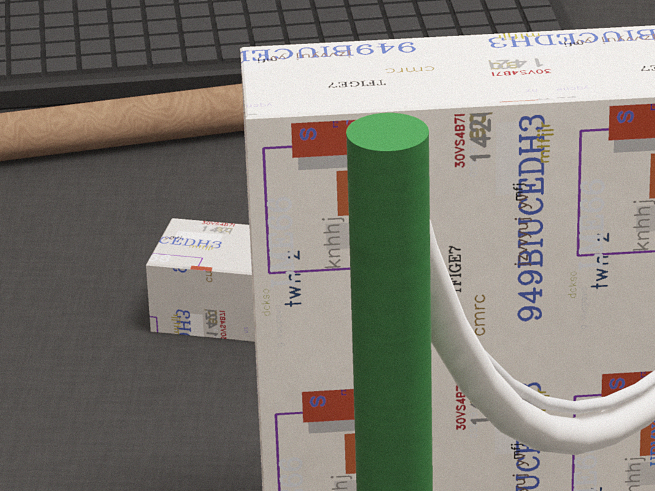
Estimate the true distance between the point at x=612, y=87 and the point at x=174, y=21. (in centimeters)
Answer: 57 centimetres
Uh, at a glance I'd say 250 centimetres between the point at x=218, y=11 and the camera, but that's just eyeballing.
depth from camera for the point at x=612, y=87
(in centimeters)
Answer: 93.5 centimetres
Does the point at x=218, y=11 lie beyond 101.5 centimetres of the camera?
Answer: yes
